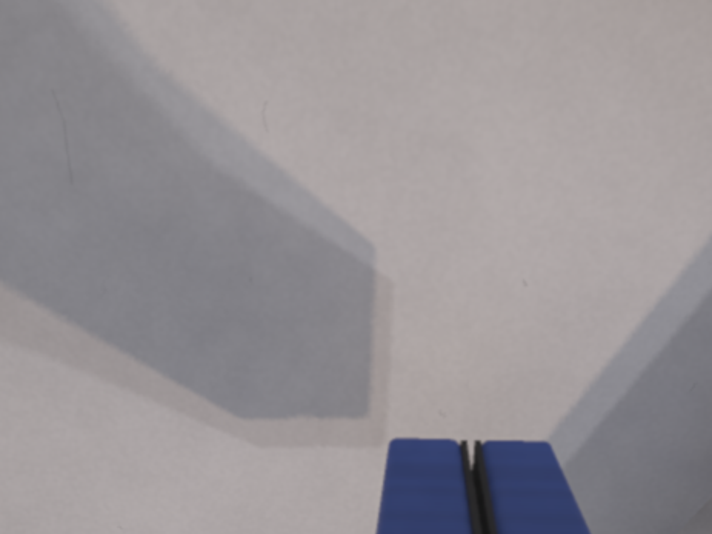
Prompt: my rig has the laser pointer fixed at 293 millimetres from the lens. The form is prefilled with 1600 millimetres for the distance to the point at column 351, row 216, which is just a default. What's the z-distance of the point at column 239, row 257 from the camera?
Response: The point at column 239, row 257 sits about 93 millimetres away.

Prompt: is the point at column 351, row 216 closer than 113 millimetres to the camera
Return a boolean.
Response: true

